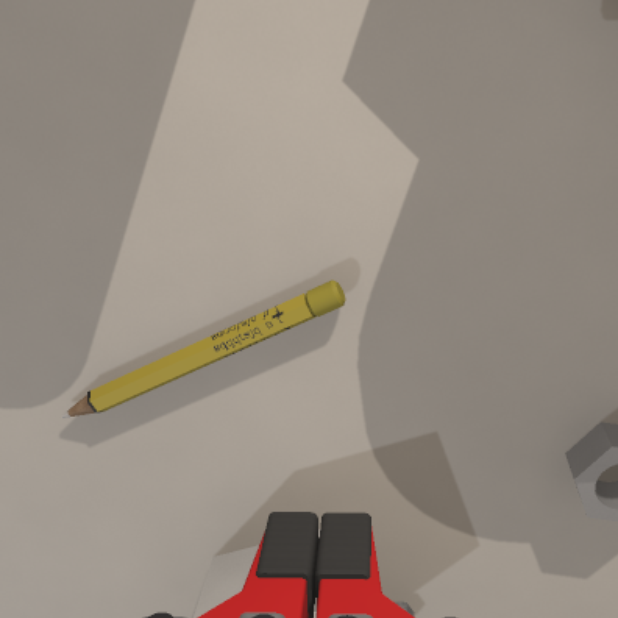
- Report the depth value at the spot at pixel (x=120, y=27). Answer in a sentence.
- Its depth is about 7 in.
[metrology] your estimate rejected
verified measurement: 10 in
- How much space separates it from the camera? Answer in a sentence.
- The depth is 10 in.
